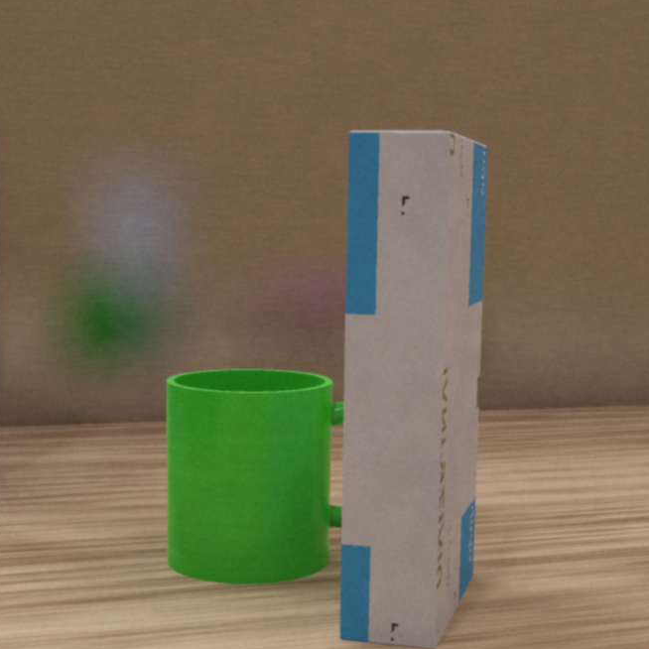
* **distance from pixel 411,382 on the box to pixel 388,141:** 3.3 in
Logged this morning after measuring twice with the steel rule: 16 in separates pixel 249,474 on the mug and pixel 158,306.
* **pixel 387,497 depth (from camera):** 17.3 in
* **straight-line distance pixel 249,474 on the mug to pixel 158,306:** 16 in
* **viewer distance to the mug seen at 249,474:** 20.1 in
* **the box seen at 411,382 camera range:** 17 in
